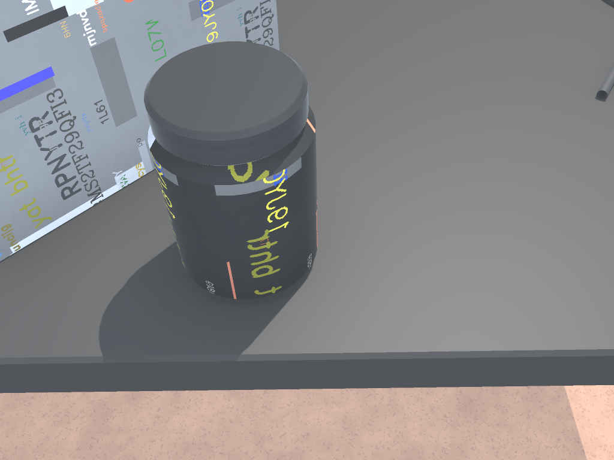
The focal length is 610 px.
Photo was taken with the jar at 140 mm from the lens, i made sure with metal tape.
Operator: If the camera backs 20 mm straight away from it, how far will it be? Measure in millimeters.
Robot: 160 mm.
